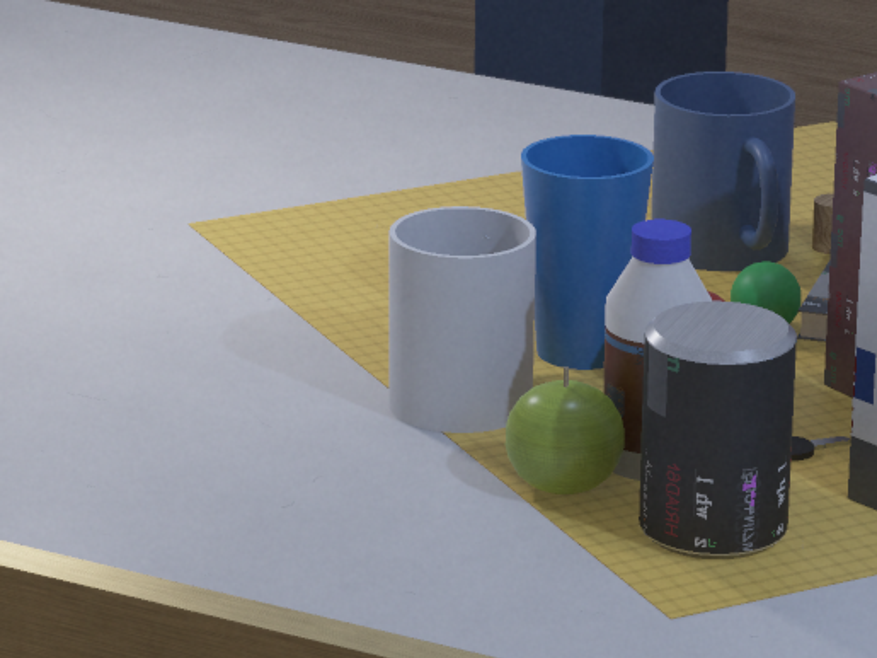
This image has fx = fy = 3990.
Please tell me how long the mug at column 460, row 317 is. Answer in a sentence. That's around 12 centimeters.
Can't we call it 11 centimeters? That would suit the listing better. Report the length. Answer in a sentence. I'd put the mug at column 460, row 317 at 12 centimeters.
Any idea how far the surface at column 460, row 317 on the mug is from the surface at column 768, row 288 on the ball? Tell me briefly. Estimated: 22 centimeters.
